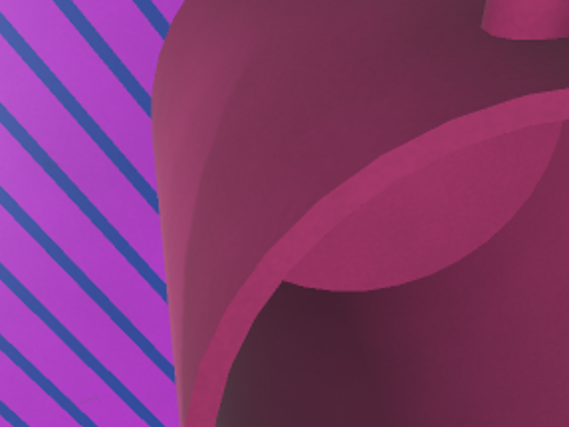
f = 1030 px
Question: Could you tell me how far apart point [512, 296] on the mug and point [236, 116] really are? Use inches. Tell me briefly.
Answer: That's roughly 3.3 in.

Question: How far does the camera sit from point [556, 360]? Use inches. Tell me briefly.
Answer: Somewhere near 6.6 in.

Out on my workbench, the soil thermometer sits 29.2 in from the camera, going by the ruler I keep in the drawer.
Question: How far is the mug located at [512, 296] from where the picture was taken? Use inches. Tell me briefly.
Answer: Depth: 7.3 in.

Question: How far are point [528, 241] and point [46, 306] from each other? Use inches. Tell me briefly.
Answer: It's about 3.6 in.

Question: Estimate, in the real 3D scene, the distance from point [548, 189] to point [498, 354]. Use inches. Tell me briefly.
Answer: I'd say 1.4 in.

